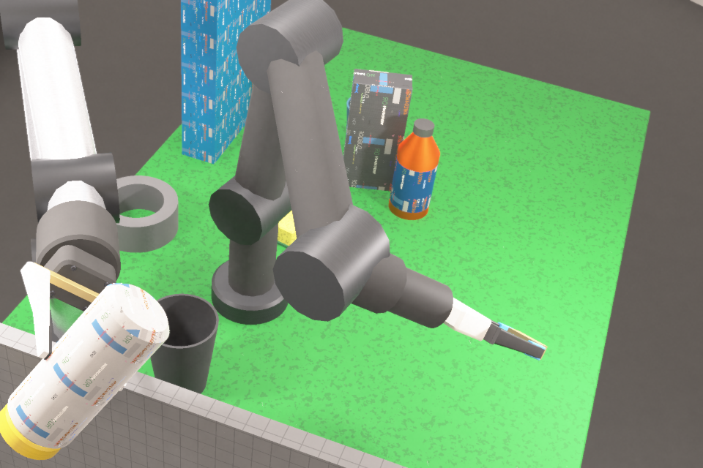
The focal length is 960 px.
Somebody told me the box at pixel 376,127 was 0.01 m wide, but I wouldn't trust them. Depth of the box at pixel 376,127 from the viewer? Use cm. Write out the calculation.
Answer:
Actual size ≈ 8.6 cm
Opposite edges: (347, 126), (404, 133)
Size in the image = √((404 − 347)² + (133 − 126)²) = 57 px
Depth = focal length × actual size ÷ size in the image = 960 × 8.6 ÷ 57 = 144.8 cm
